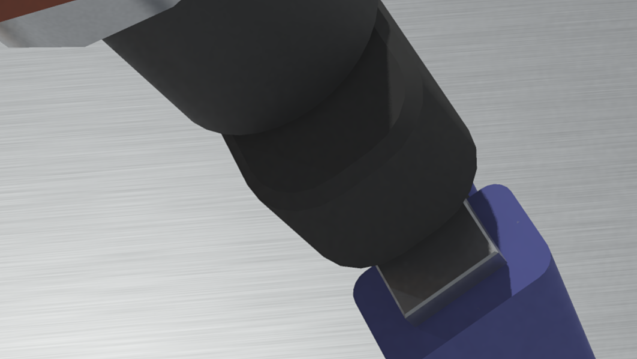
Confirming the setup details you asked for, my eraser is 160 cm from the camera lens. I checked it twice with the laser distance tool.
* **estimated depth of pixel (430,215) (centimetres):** 28.1
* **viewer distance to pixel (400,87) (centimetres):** 26.7
